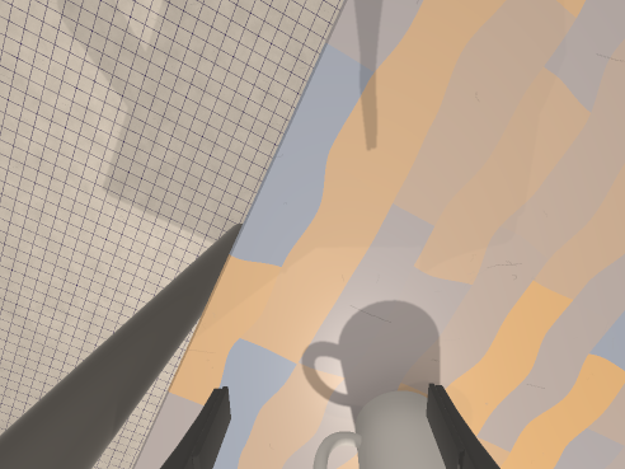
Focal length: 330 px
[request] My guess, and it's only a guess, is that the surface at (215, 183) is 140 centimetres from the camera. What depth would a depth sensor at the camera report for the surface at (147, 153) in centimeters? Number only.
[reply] 109.5
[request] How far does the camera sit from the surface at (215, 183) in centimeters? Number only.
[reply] 111
